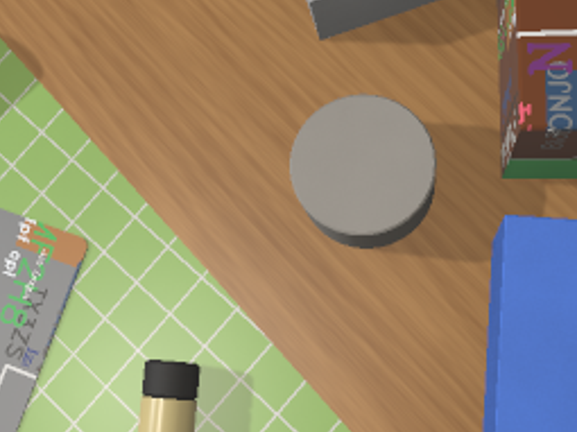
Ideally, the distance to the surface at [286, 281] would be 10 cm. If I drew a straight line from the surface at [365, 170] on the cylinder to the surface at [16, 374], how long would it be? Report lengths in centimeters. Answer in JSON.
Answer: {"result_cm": 12.7}
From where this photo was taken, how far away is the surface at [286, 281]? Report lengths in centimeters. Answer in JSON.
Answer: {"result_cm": 28.6}
